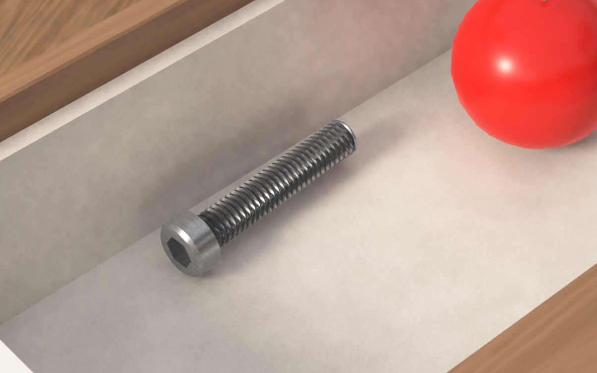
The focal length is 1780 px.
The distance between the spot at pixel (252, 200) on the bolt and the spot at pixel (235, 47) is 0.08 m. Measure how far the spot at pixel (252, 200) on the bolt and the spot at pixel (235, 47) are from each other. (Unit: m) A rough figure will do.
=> 0.08 m
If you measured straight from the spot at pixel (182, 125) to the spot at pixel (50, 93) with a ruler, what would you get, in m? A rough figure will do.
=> about 0.09 m
